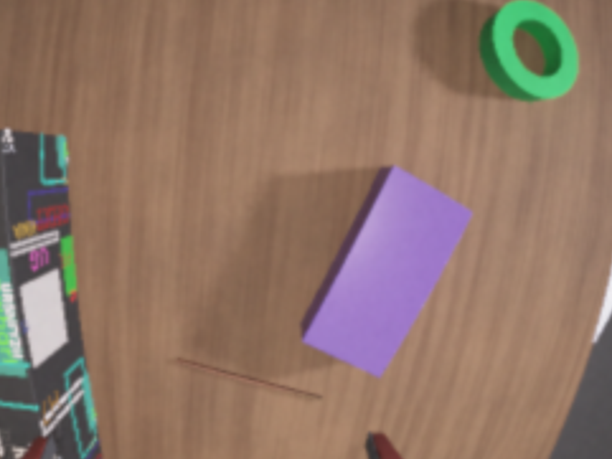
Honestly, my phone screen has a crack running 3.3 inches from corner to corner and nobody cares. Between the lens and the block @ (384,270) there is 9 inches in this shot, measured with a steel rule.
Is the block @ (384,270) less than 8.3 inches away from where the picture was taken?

No

